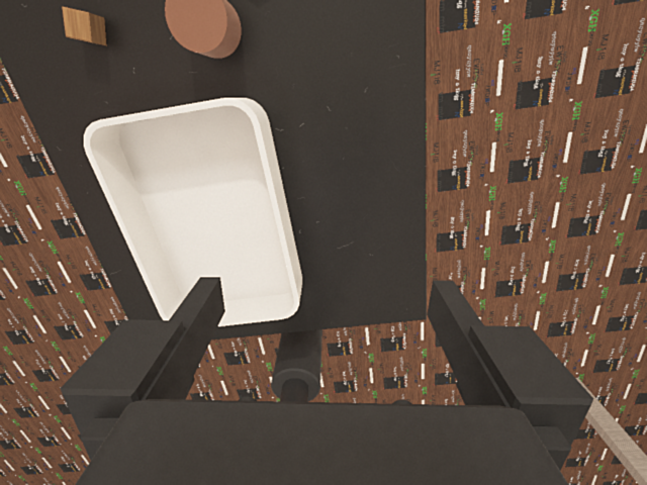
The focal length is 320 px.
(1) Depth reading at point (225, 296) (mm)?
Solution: 511 millimeters
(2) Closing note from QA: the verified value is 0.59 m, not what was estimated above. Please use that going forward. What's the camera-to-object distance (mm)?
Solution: 590 millimeters
